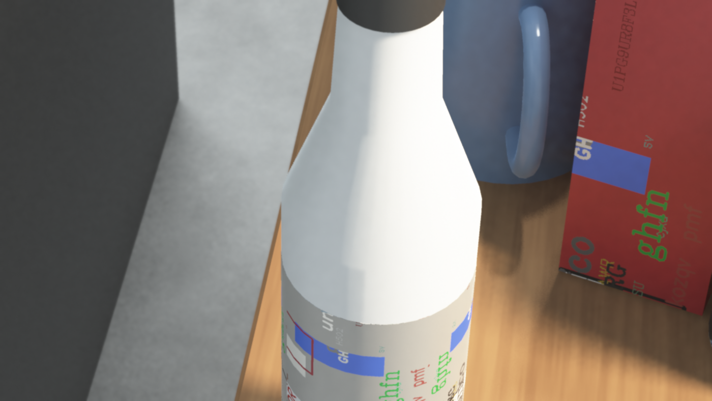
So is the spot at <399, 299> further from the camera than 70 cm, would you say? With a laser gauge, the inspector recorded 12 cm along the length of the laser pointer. no
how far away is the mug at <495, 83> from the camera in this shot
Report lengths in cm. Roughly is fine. about 76 cm
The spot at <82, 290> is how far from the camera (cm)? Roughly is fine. about 174 cm
